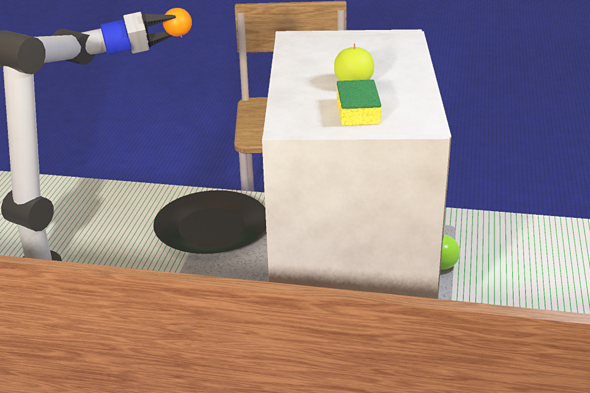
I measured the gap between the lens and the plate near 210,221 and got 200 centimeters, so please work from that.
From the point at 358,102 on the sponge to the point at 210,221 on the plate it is 66.7 centimeters.
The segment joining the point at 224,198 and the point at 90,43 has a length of 46.7 centimeters.
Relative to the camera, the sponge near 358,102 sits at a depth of 144.3 centimeters.
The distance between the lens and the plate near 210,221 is 200 centimeters.
